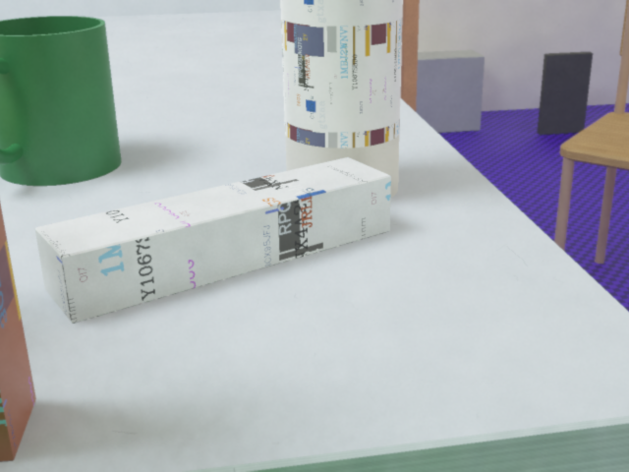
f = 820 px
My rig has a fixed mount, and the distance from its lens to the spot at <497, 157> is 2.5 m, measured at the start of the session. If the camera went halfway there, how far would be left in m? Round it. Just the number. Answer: 1.25
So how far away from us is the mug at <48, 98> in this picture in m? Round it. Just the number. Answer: 0.41
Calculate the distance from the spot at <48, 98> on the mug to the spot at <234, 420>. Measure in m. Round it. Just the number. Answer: 0.23
